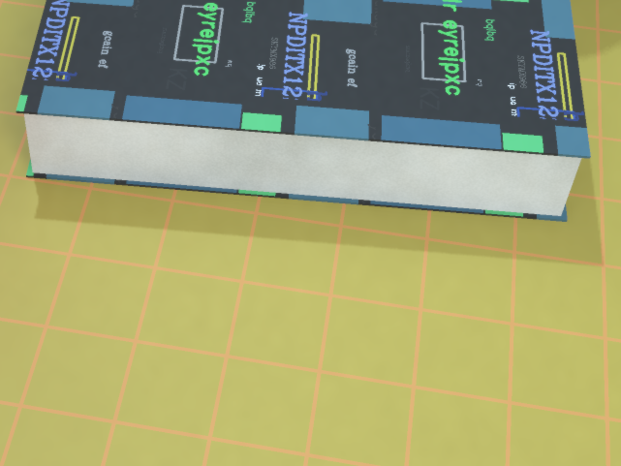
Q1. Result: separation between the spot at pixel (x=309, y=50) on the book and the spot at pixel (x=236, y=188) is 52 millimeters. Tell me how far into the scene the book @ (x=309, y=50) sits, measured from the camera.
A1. about 418 millimeters

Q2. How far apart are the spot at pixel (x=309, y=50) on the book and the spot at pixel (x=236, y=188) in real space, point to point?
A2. 52 millimeters

